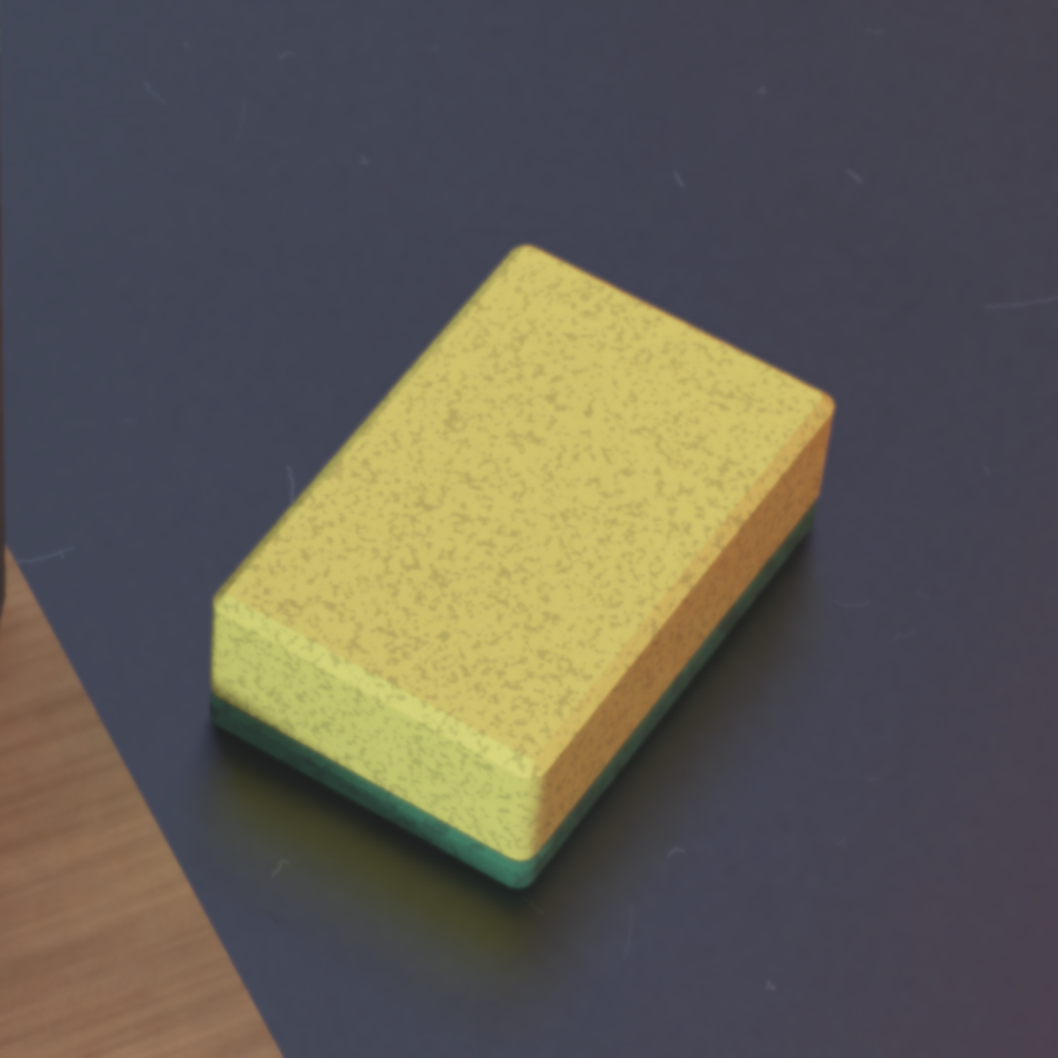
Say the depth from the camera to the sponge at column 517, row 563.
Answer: Approx. 79.5 cm.
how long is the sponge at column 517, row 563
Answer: Approx. 9.1 cm.
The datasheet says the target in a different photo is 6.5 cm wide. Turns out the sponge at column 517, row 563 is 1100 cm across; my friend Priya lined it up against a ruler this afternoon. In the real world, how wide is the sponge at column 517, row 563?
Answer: About 6.2 cm, going by the photo. Is 1100 cm a typo?
